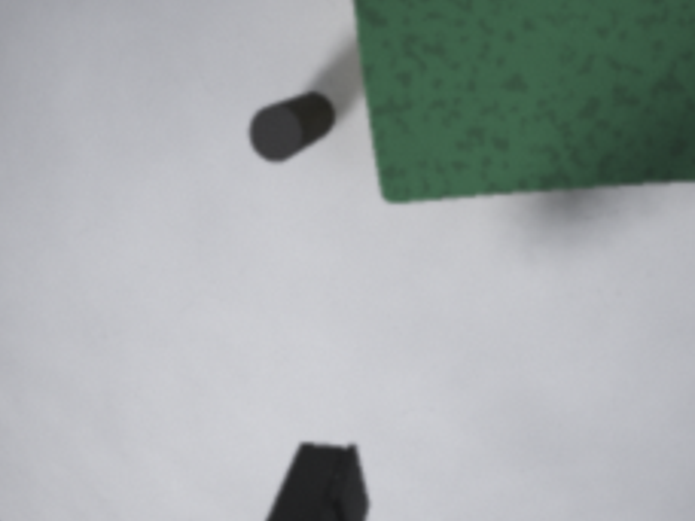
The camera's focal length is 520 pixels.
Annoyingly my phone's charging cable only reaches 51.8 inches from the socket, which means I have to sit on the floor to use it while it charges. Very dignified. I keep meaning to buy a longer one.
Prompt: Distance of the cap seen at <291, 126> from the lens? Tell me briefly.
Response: Depth: 5.4 inches.

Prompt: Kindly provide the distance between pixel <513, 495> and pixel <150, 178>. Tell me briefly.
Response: Roughly 7.9 inches.

